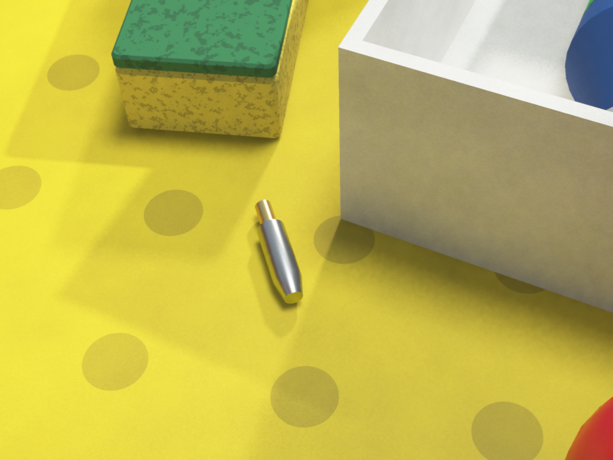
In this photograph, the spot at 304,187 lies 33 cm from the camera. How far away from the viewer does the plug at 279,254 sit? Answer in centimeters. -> around 30.2 cm
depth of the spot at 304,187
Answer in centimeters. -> 33 cm
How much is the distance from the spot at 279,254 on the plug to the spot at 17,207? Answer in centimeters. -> around 9.4 cm
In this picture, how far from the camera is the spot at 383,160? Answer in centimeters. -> around 28.9 cm
